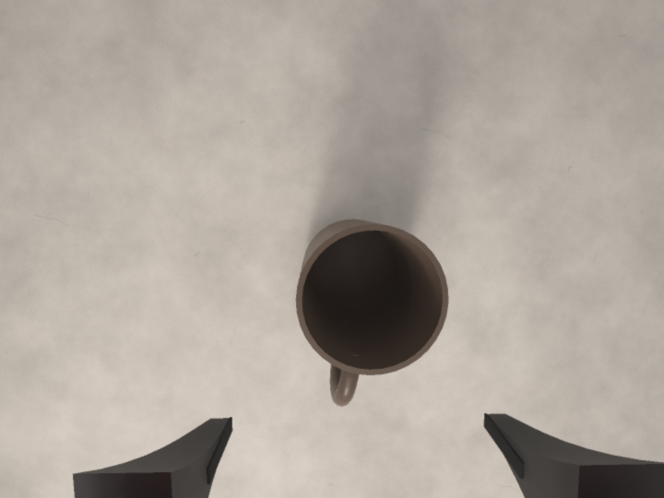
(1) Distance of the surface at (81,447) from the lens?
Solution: 32.5 centimetres
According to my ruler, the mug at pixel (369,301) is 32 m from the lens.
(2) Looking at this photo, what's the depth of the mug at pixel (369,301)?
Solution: About 32 centimetres, going by the photo. Is 32 m a typo?
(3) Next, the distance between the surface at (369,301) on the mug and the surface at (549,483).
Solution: 21.8 centimetres
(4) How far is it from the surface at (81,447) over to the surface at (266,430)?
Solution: 14.4 centimetres
